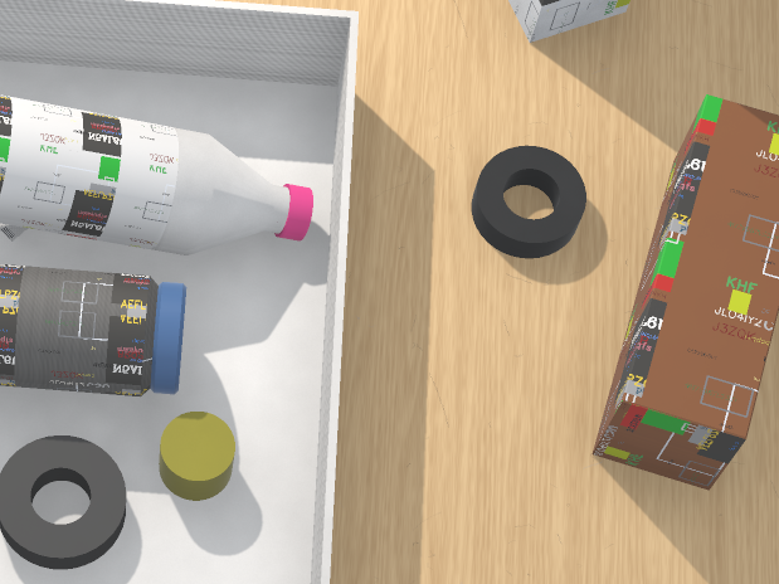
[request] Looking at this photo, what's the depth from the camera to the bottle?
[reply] 116.9 centimeters
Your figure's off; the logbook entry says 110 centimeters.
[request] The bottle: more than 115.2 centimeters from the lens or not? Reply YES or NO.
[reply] NO
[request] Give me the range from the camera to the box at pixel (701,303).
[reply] 108.5 centimeters
